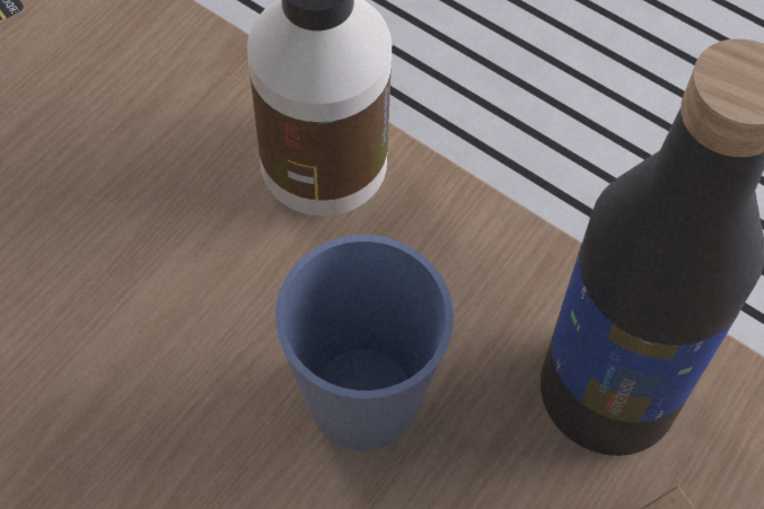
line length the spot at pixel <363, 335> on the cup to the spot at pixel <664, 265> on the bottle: 17 cm
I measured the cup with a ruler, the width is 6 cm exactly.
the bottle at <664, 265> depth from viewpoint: 37 cm
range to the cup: 49 cm
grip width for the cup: 6 cm
